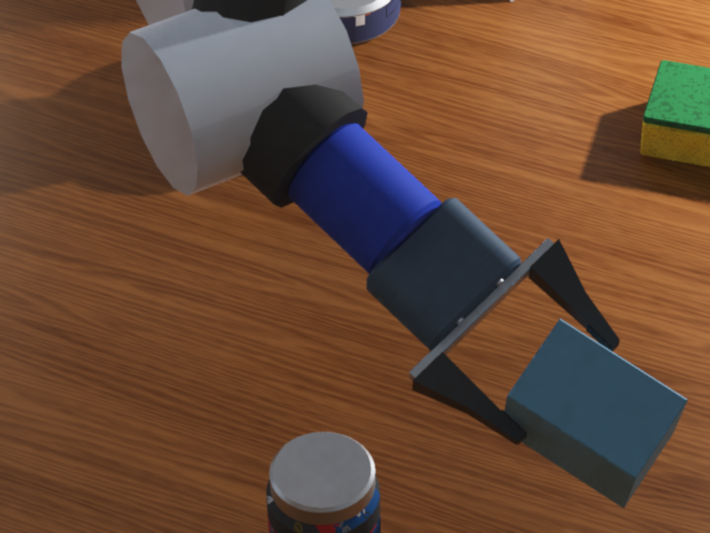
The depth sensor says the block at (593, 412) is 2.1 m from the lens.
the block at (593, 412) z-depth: 2.1 m.
